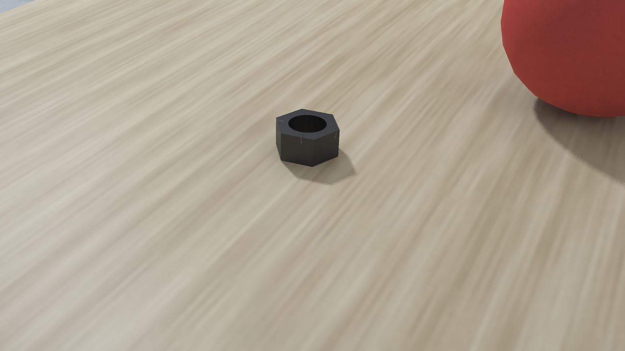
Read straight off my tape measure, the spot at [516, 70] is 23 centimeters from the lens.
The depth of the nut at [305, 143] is 19.9 centimeters.
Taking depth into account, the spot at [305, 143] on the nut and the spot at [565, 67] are 7.7 centimeters apart.
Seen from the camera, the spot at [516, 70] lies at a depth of 23 centimeters.
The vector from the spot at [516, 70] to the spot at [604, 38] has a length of 3.4 centimeters.
